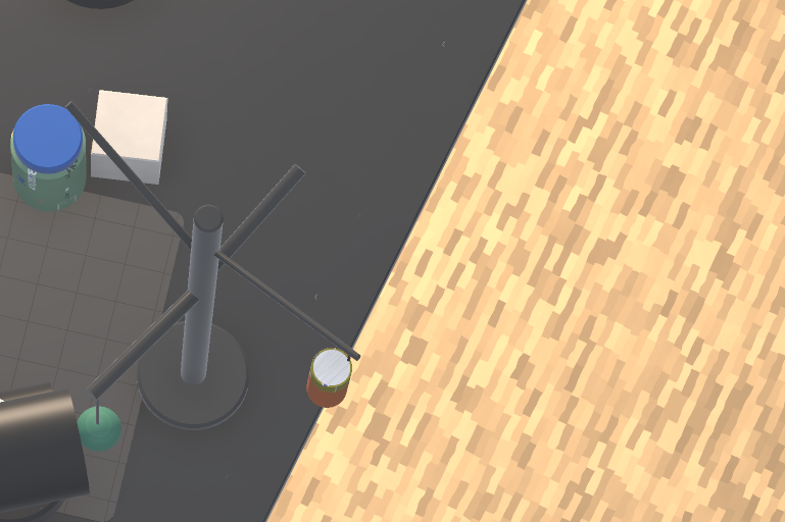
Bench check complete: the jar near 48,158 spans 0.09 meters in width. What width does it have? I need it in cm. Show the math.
Physical span ≈ 9.0 cm (from the question)
So the width is 9.0 cm.
